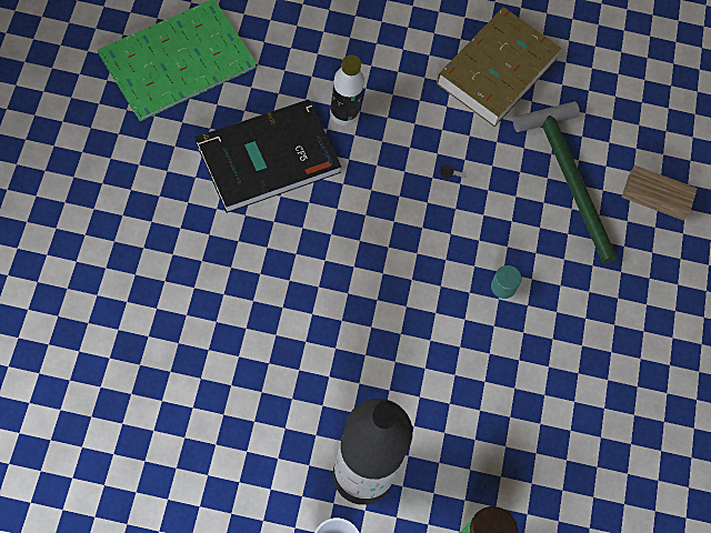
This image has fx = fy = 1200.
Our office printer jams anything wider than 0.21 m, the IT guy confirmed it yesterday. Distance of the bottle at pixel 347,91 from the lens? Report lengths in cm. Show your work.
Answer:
Real span ≈ 4.4 cm
Endpoints: (334, 88), (361, 92)
Apparent span = √((361 - 334)² + (92 - 88)²) = 27 px
Distance = focal length × real span / apparent span = 1200 × 4.4 / 27 = 195.6 cm
